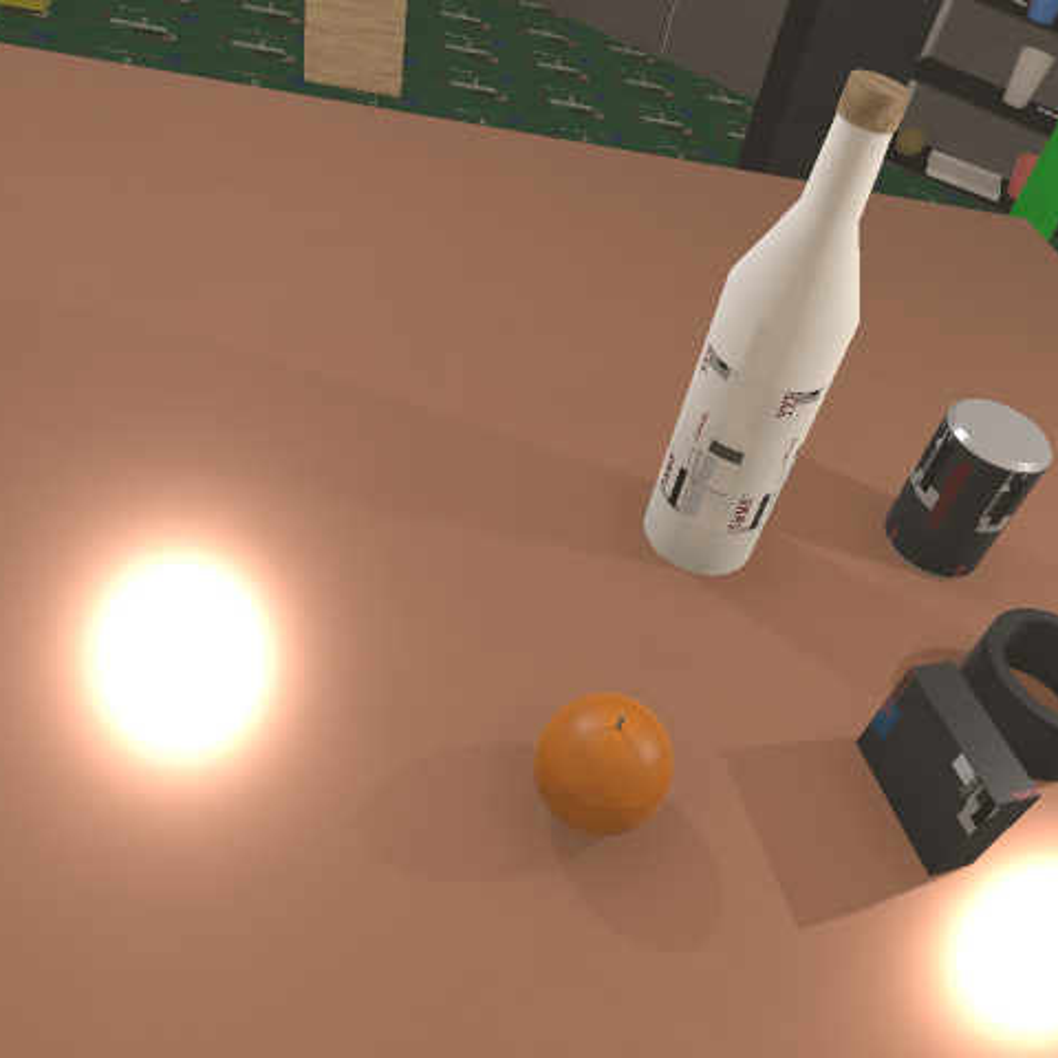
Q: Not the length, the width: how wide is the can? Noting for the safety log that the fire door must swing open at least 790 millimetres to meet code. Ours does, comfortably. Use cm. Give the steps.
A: Distance ≈ 63.4 cm
Edges: (919, 461), (1010, 516)
Size in pixels = sqrt((1010 - 919)^2 + (516 - 461)^2) = 106 px
Focal length ≈ 950 px
True size = distance * size in pixels / focal length = 63.4 * 106 / 950 = 7.1 cm
